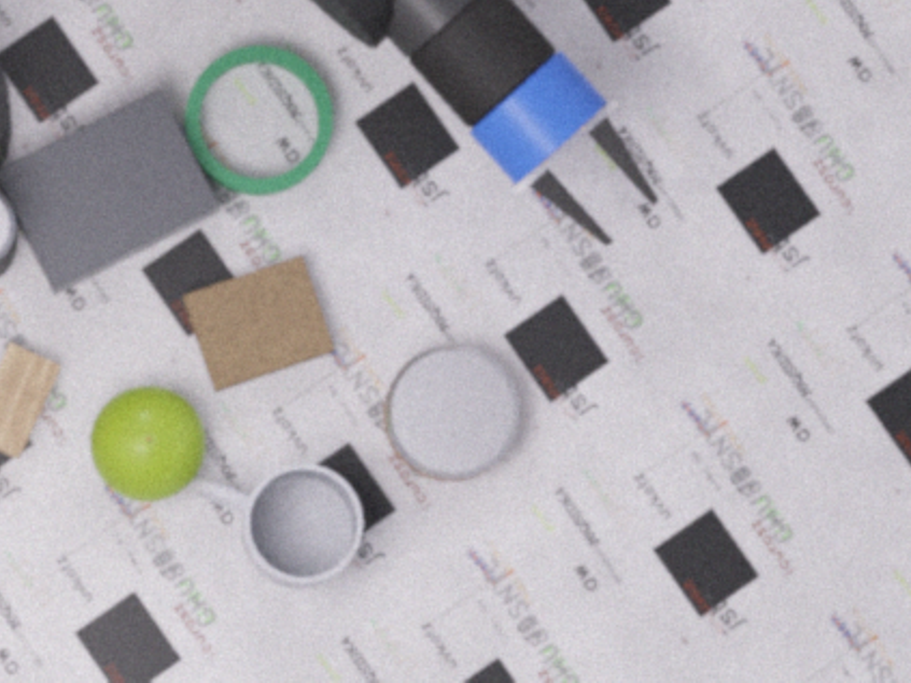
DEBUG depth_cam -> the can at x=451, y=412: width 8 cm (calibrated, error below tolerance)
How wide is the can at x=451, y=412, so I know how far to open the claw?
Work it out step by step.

True span = 8.0 cm (given)
No estimate is needed, so the answer is 8.0 cm.
